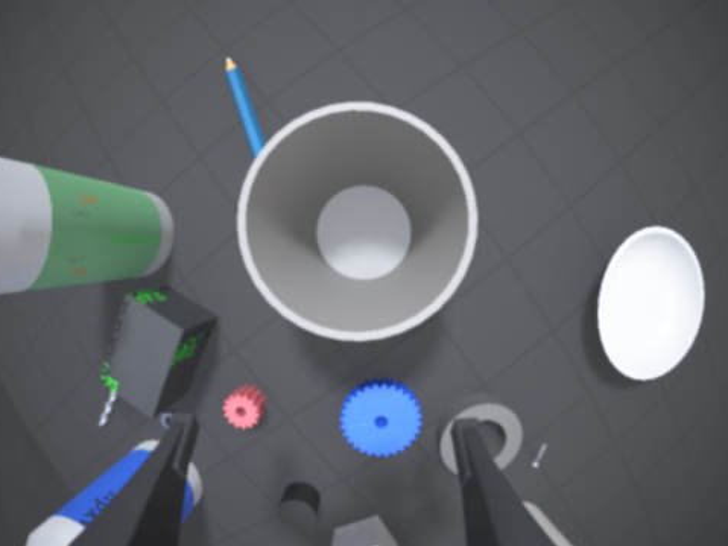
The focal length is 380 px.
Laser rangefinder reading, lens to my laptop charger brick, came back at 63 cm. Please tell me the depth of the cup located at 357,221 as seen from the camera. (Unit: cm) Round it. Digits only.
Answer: 22
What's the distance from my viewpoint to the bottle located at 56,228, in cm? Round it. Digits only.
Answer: 13
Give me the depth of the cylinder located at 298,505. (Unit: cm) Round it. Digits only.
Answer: 22
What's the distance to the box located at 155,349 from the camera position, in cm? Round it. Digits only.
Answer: 19
